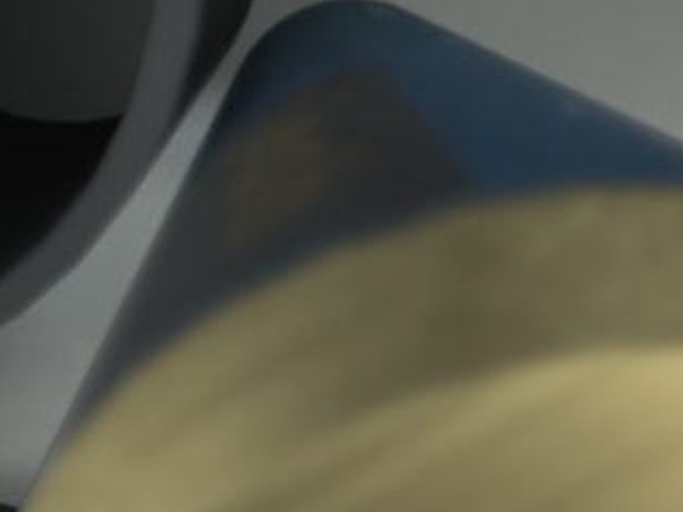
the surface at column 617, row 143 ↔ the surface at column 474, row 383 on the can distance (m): 0.015
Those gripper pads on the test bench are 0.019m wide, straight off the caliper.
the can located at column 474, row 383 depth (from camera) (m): 0.023
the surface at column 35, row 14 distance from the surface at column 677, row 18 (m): 0.132
